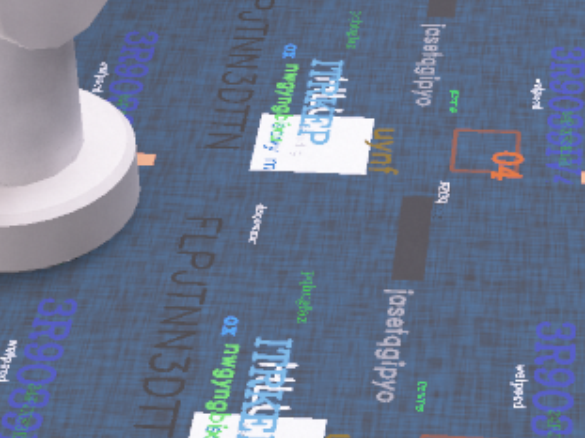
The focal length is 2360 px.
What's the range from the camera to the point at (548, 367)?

41.6 inches

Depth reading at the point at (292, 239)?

44.8 inches

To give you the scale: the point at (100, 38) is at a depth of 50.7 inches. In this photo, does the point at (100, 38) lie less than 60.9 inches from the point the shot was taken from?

yes

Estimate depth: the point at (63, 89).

43.7 inches

